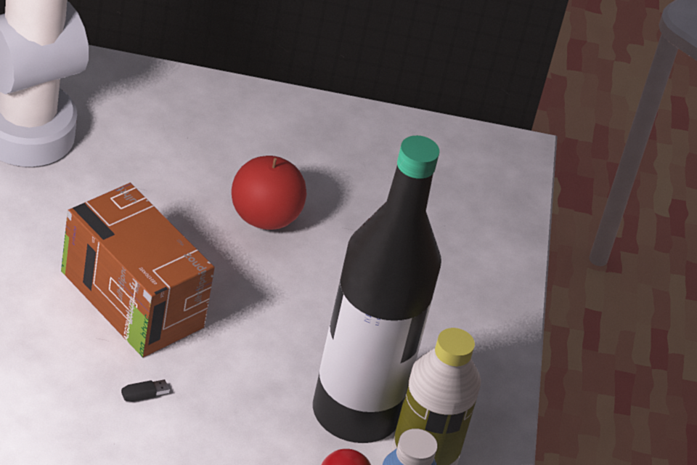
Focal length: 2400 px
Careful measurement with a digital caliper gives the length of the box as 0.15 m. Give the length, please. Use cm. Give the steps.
Actual size = 15.0 cm (from the question)
No estimate is needed, so the answer is 15.0 cm.
